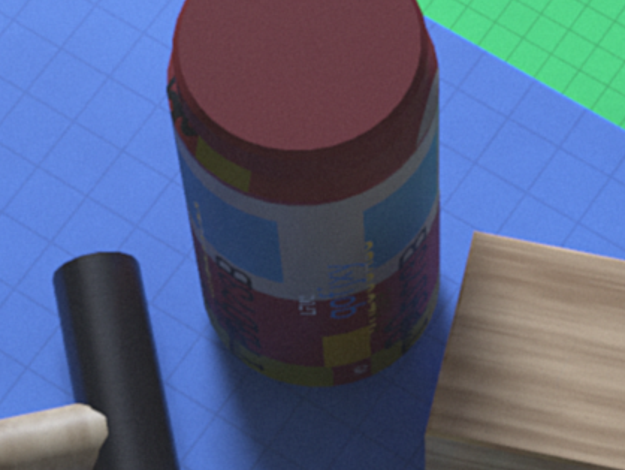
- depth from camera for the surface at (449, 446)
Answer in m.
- I'd say 0.806 m.
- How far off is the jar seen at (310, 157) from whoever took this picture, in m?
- About 0.776 m.
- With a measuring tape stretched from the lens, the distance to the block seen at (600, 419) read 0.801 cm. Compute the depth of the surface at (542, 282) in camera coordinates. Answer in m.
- The surface at (542, 282) sits about 0.819 m away.
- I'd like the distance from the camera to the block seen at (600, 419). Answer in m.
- About 0.801 m, going by the photo. Is 0.801 cm a typo?
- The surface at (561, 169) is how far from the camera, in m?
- About 0.939 m.
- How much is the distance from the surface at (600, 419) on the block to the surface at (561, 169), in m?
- They're about 0.155 m apart.
